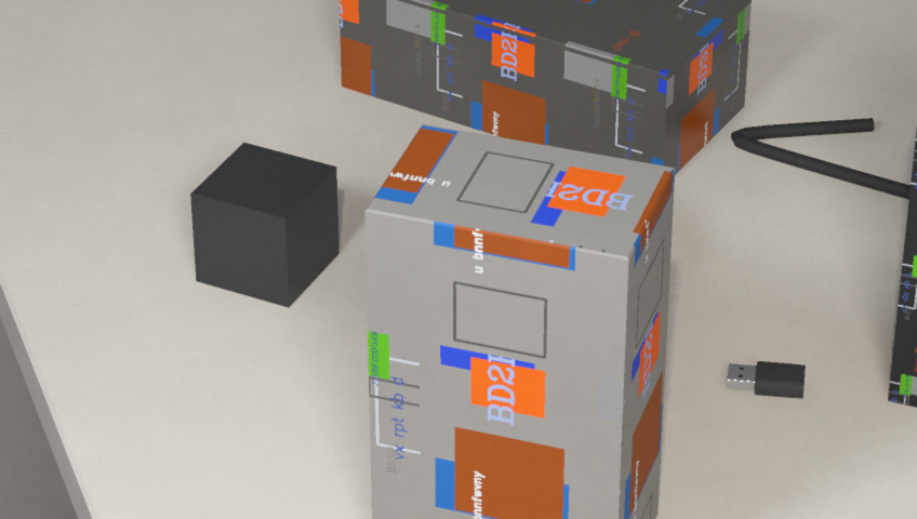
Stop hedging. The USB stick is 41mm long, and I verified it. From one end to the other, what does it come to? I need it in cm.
4.1cm
